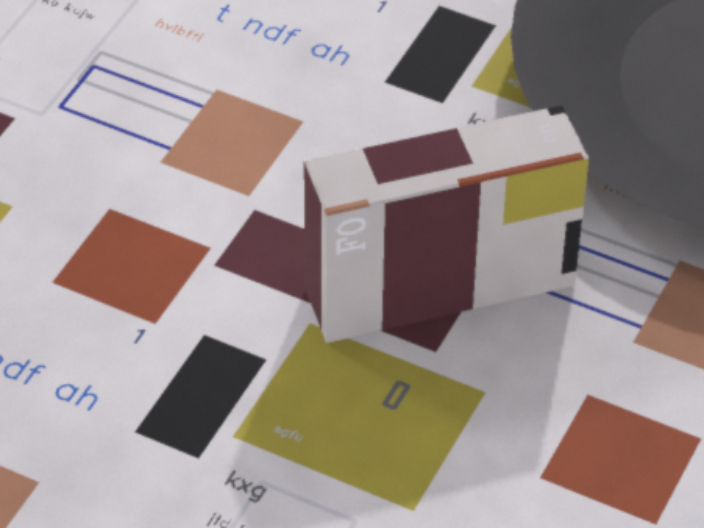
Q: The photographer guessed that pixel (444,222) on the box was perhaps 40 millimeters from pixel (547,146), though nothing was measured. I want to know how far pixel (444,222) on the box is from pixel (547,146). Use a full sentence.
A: The straight-line distance between pixel (444,222) on the box and pixel (547,146) is 41 millimeters.
